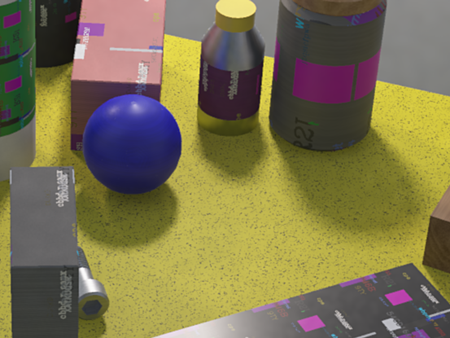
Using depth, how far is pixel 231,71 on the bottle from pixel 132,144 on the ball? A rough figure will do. Roughly 12 cm.
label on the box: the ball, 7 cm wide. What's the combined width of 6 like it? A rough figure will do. That would be 42 cm.
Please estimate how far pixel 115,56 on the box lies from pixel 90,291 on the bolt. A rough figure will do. 23 cm
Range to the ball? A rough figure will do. 116 cm from the camera.
